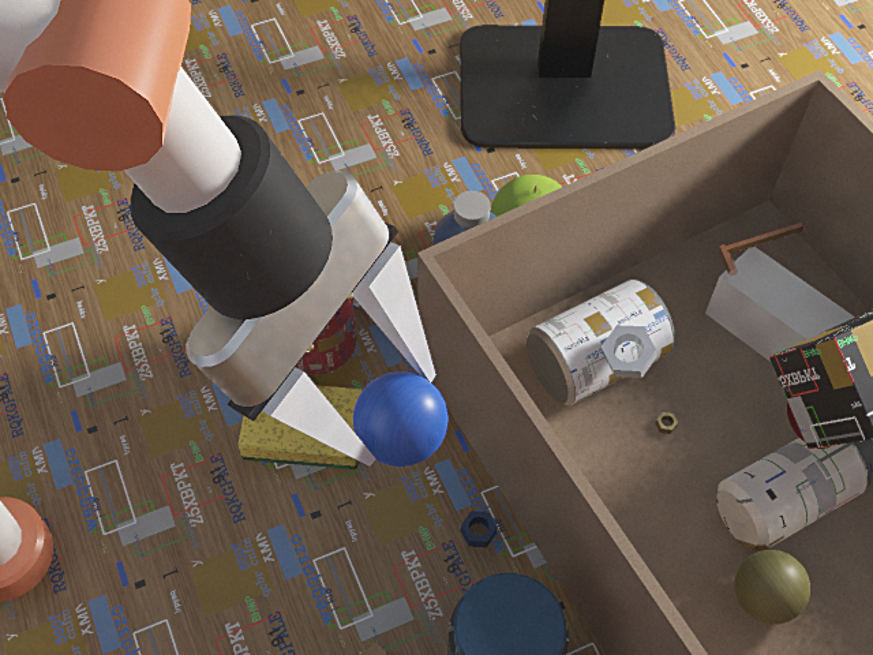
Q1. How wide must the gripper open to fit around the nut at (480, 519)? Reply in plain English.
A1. The nut at (480, 519) measures 2.8 centimeters across.

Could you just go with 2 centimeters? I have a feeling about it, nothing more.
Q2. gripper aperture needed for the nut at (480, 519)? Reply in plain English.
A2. The span of the nut at (480, 519) from edge to edge is 2.8 centimeters.

